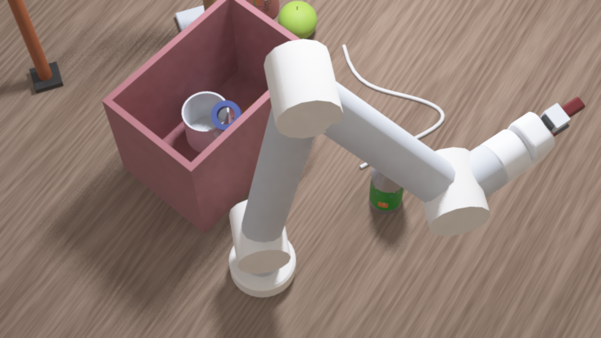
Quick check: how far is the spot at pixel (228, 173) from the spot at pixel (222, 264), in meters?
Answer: 0.16 m.
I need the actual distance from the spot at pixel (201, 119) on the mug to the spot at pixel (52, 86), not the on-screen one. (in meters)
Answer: 0.29 m.
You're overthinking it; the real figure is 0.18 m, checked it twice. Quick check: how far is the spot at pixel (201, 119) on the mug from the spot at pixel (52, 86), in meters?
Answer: 0.18 m.
